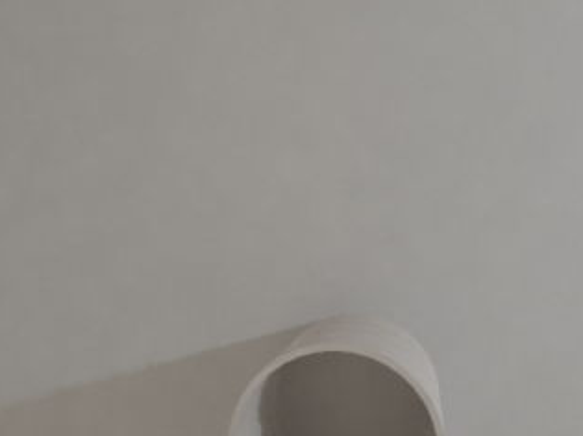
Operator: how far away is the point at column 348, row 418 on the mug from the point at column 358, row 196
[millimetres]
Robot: 116
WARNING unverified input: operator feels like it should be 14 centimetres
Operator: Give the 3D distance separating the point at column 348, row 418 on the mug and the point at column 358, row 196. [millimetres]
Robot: 116
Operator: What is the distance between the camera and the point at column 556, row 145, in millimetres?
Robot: 284
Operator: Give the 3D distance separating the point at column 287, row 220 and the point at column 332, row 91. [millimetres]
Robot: 71
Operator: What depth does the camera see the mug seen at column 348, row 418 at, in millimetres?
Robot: 301
